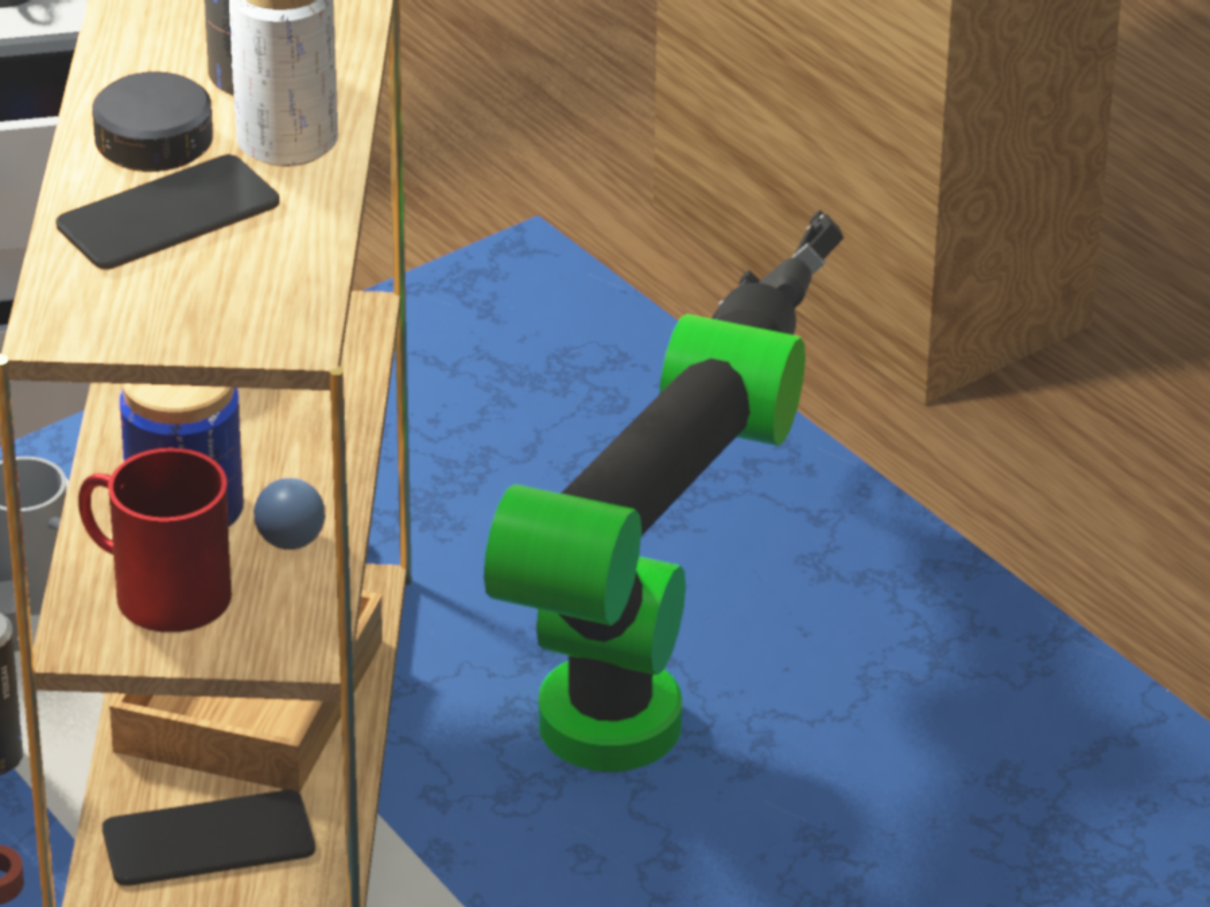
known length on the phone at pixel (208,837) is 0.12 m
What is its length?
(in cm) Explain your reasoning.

Actual size: about 12.0 cm (given)
Answer: 12.0 cm
